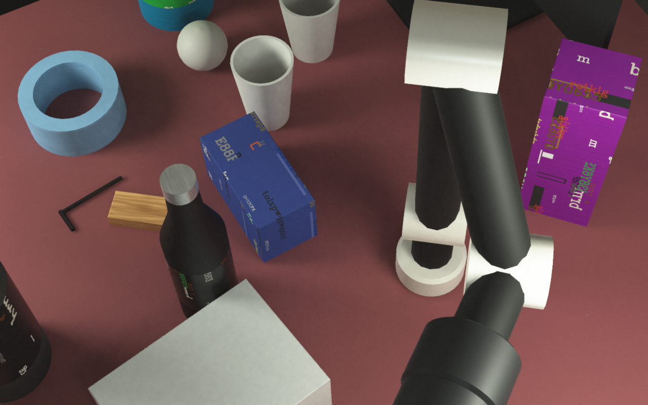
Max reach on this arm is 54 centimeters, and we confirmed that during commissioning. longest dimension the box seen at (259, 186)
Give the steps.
Distance ≈ 110.2 cm
Edge pixels: (222, 126), (297, 244)
Size in the image = √((297 - 222)² + (244 - 126)²) = 140 px
Focal length ≈ 1080 px
Real size = distance · size in the image / focal length = 110.2 · 140 / 1080 = 14.3 cm
